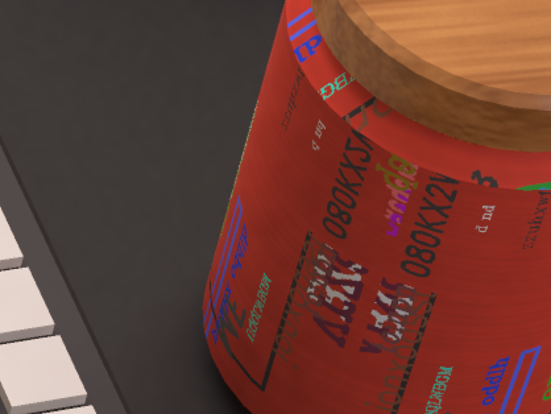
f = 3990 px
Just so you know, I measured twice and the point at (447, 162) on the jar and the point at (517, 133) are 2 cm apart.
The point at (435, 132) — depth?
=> 101.8 cm.
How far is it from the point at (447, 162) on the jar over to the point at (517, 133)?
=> 2 cm
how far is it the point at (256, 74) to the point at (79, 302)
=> It comes to 11.7 cm.
